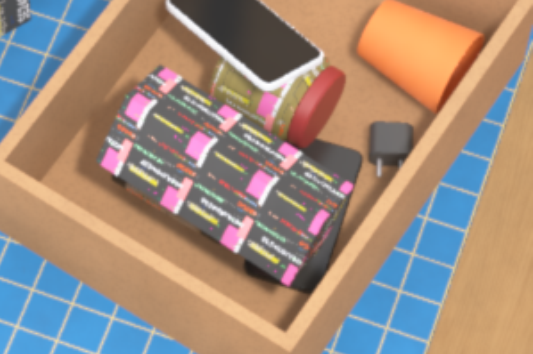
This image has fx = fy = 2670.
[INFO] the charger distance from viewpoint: 8 feet
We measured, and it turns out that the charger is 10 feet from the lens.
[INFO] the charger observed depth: 10 feet
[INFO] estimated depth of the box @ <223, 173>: 9 feet
